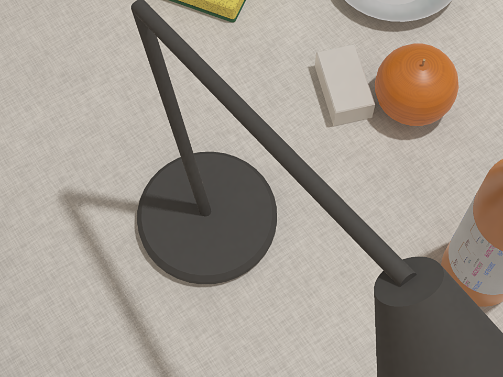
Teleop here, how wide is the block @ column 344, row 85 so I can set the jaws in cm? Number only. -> 4.7
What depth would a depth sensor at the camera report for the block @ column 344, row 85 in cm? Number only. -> 96.1
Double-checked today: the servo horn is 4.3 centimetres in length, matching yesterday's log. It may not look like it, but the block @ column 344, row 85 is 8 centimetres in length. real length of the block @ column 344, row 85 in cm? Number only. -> 8
